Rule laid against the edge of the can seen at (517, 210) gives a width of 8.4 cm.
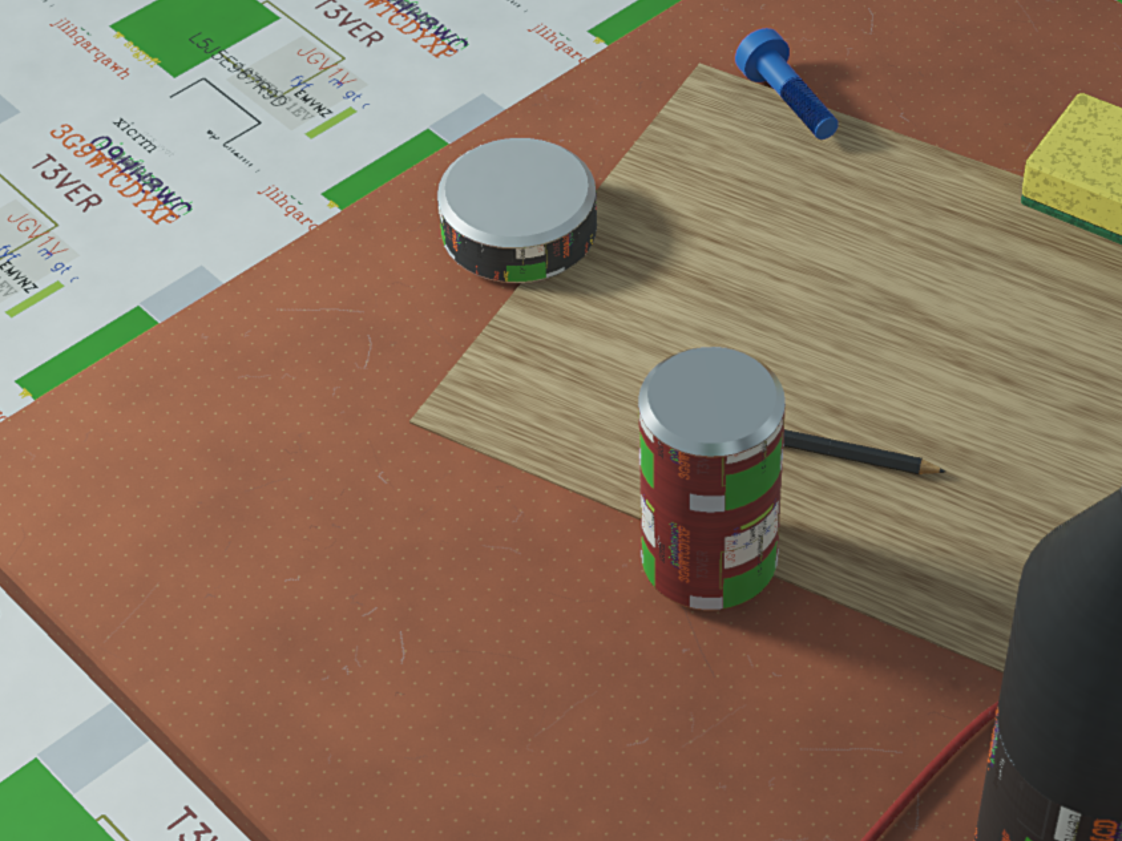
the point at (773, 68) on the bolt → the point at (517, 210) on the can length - 19.3 cm.
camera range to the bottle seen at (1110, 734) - 86.4 cm.
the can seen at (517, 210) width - 8.4 cm.
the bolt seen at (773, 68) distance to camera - 138.8 cm.
